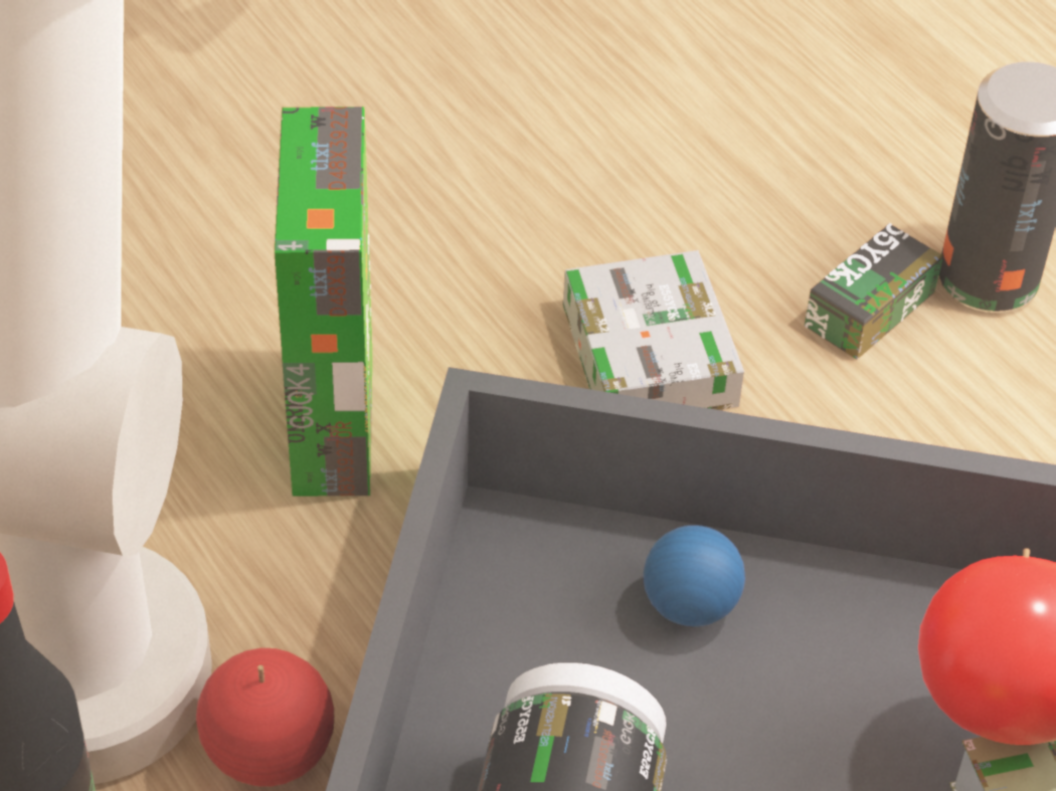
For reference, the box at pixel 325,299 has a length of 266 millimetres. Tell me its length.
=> 266 millimetres
